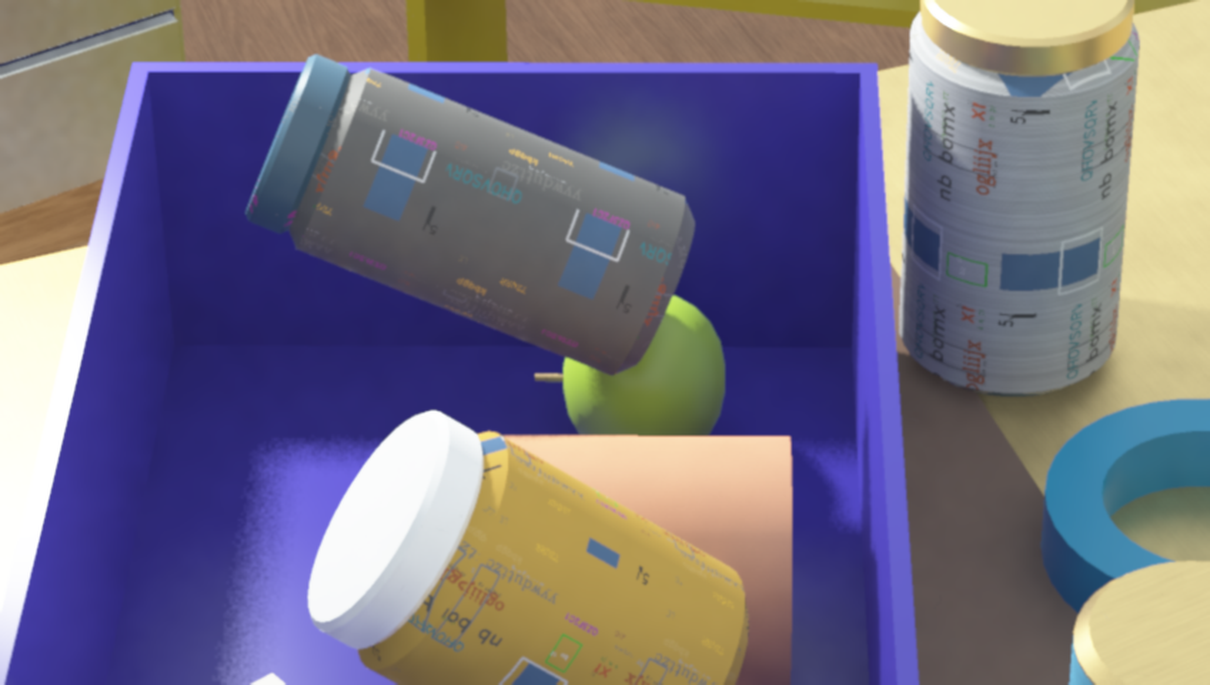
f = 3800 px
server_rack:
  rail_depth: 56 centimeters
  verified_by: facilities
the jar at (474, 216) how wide 6 centimeters
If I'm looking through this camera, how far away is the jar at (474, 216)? 123 centimeters
